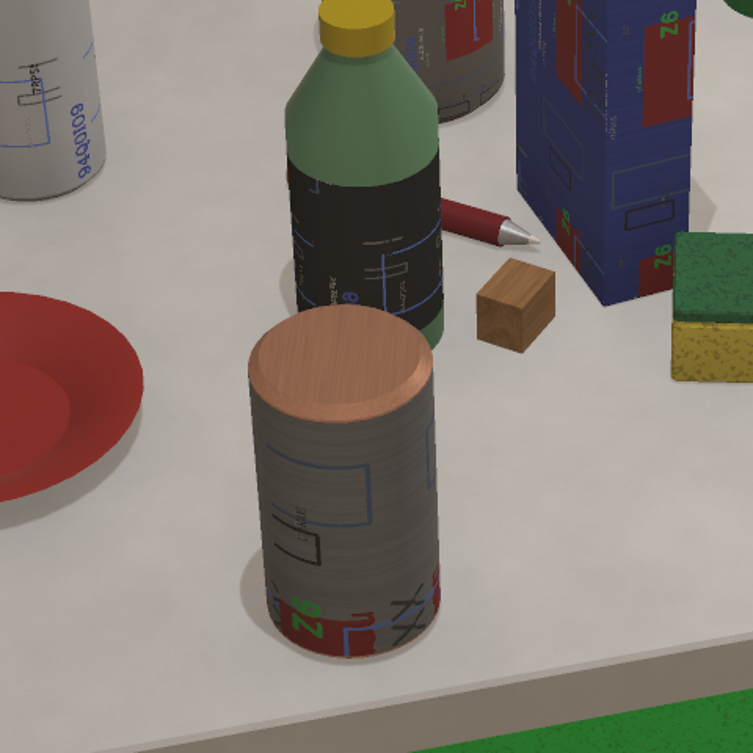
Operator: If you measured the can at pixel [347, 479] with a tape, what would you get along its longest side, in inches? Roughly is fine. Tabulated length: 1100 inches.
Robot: 1100 inches can't be right. It looks like about 5 inches.
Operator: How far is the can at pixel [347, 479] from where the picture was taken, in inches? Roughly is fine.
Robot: 41 inches
